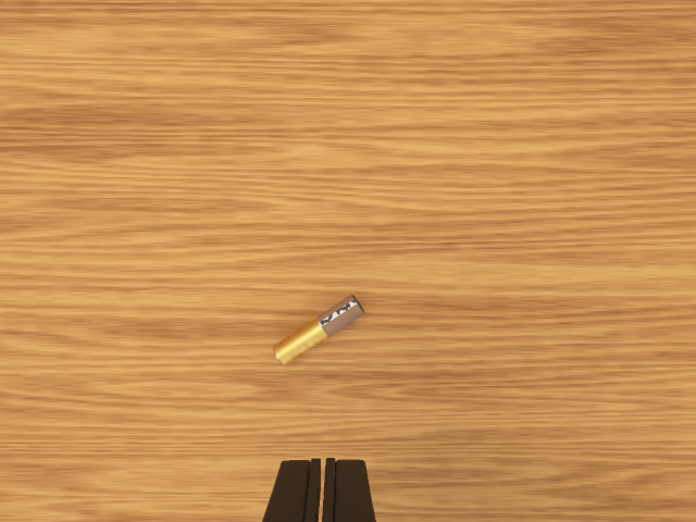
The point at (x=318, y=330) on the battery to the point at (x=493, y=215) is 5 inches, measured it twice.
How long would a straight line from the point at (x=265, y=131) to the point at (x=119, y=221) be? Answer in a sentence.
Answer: It comes to 4 inches.
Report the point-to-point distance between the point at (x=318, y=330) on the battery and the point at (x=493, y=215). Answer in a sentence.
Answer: I get 5 inches.
